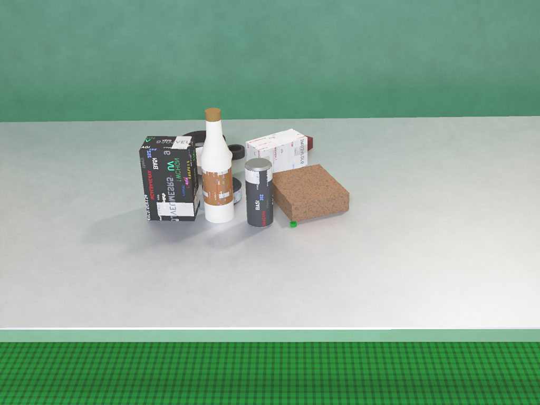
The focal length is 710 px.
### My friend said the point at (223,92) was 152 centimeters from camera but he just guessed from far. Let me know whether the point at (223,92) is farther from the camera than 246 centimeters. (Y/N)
N

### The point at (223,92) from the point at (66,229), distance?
77 centimeters

